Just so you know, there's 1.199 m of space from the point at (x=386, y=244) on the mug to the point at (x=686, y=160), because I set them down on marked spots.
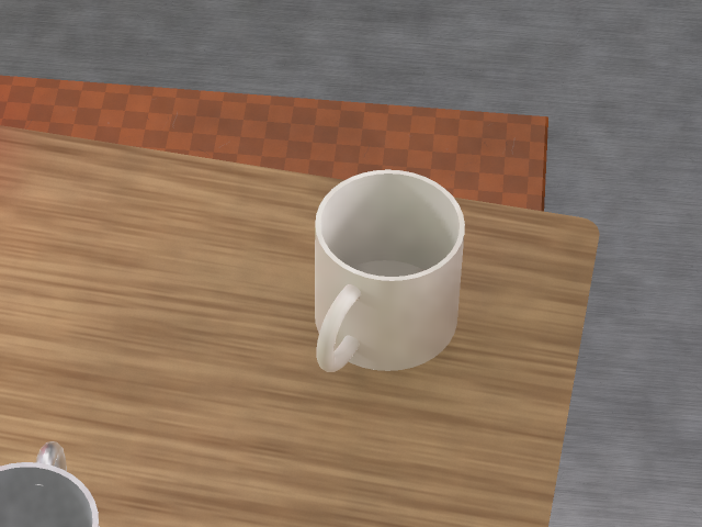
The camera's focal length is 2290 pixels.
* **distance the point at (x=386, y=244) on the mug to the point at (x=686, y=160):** 1.199 m
